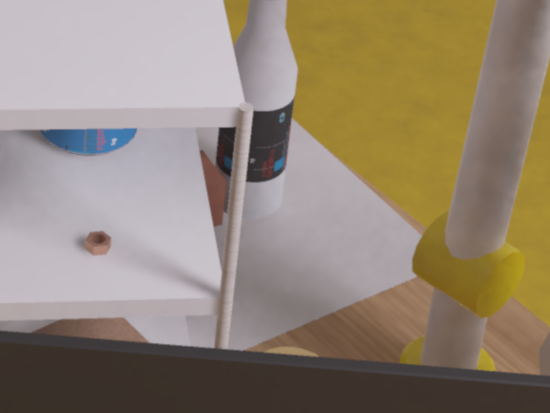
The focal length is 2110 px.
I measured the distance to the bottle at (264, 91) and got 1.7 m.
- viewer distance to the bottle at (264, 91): 1.7 m
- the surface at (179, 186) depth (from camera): 1.526 m
